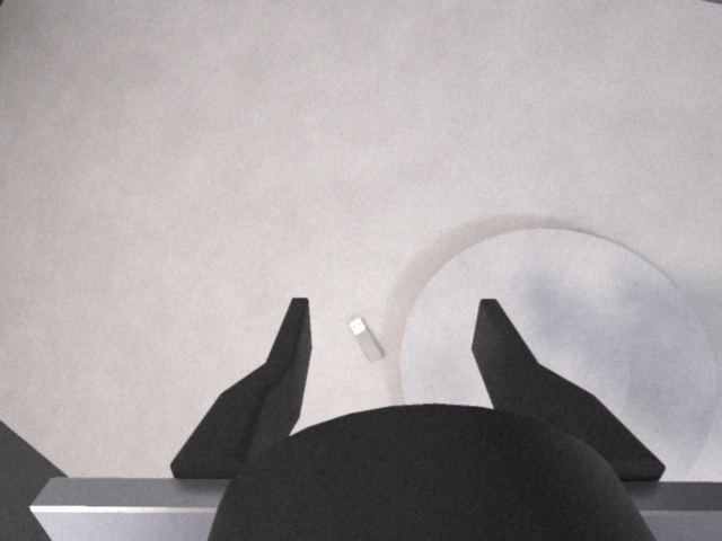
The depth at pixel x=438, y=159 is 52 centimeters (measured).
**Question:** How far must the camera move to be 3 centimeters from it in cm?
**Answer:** 49 centimeters

